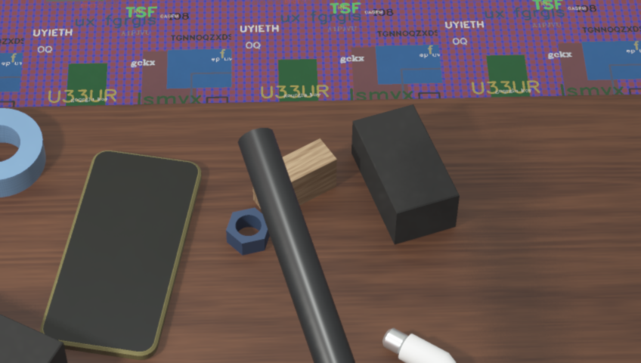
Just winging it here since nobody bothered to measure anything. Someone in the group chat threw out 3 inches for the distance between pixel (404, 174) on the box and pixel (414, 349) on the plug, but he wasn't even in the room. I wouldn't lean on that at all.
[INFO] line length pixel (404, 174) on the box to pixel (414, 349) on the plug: 4.8 inches
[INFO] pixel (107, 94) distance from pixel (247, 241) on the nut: 48.6 inches
